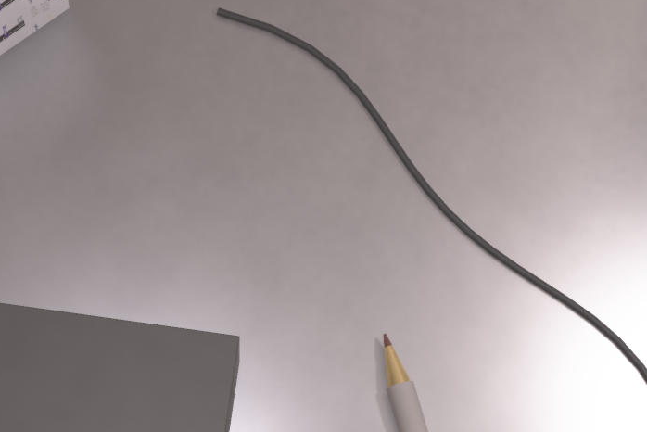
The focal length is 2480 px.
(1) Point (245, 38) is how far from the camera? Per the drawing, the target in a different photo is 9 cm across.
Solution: Somewhere near 158 cm.
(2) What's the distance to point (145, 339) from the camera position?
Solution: I'd estimate 144 cm.
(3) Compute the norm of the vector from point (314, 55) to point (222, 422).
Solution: Just about 27 cm.
